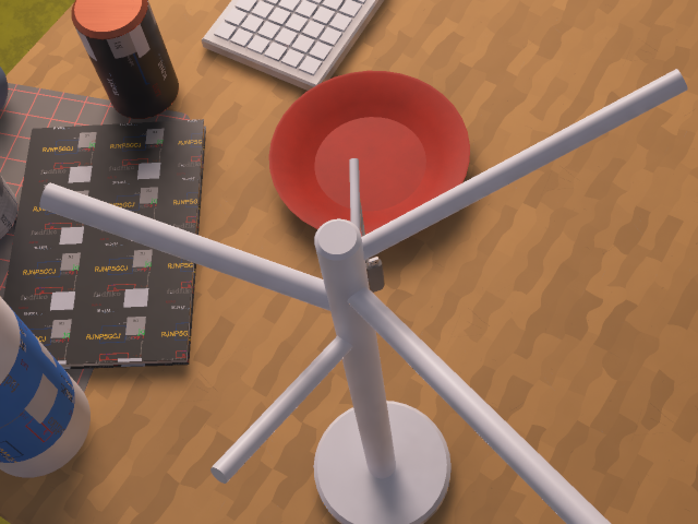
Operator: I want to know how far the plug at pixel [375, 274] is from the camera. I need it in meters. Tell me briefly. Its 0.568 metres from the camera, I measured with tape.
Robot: Depth: 0.568 metres.
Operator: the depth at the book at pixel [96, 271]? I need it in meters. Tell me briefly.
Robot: The depth is 0.685 metres.
